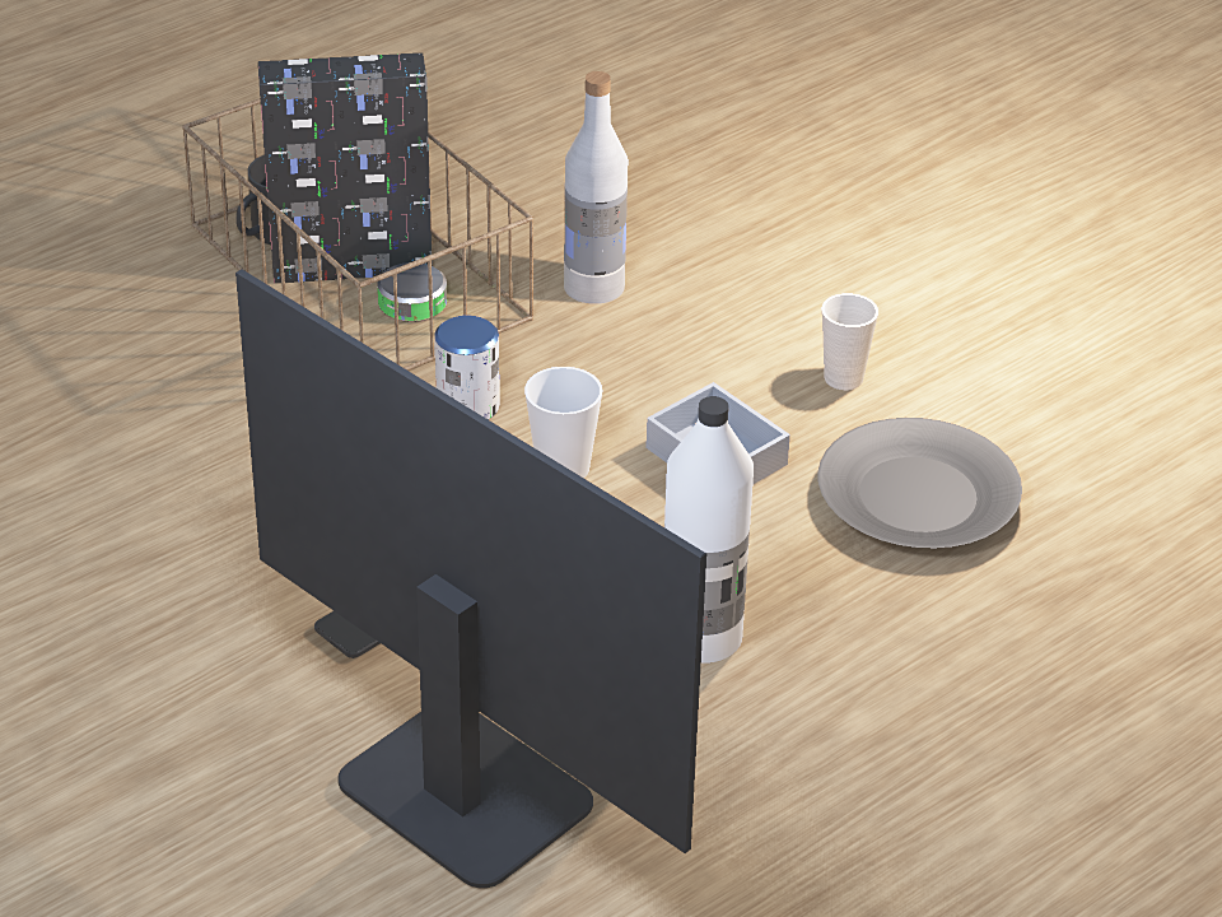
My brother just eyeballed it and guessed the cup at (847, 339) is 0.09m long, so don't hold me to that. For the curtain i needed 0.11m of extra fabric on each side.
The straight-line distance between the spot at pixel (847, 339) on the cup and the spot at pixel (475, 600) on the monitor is 0.82m.
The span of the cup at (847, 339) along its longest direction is 0.11m.
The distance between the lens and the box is 3.28m.
